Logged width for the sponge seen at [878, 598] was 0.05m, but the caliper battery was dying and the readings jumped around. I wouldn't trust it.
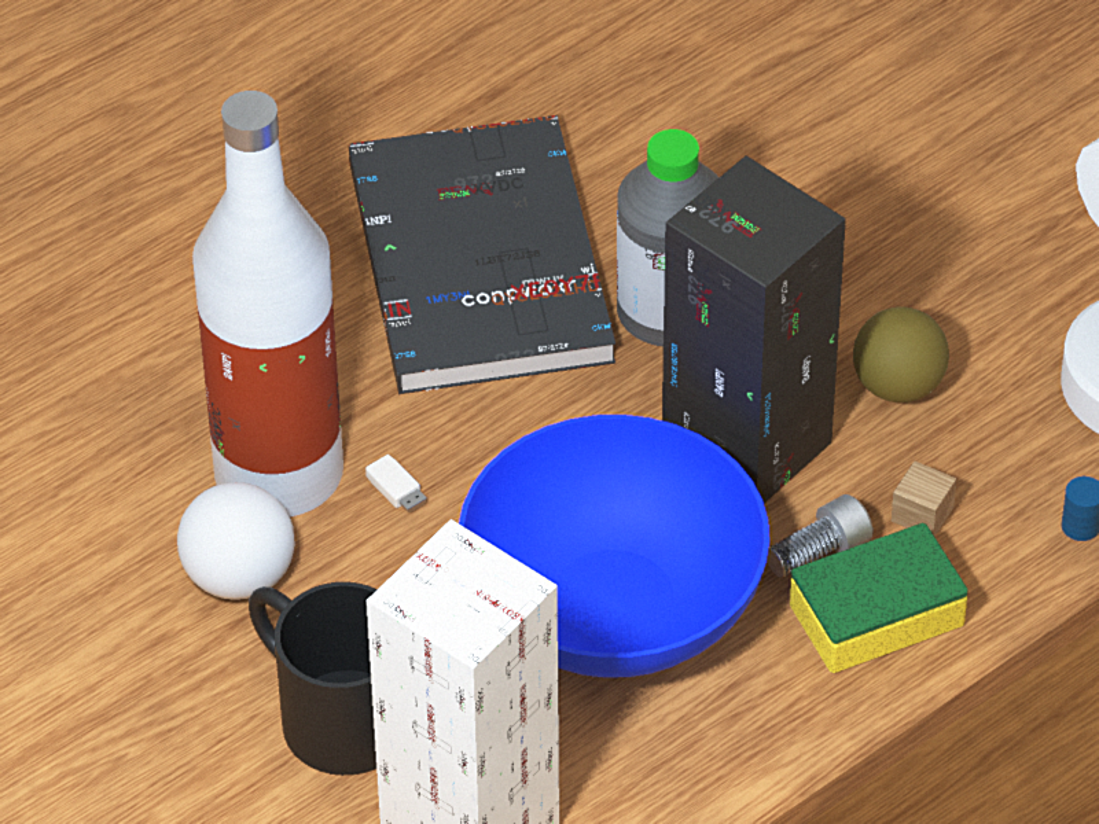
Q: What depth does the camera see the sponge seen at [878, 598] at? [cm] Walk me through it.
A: Real size: about 6.2 cm
Endpoints: (860, 545), (897, 649)
Size in pixels = sqrt((897 - 860)^2 + (649 - 545)^2) = 110 px
Focal length: about 4570 px
Distance = focal length * real size / size in pixels = 4570 * 6.2 / 110 = 257.6 cm
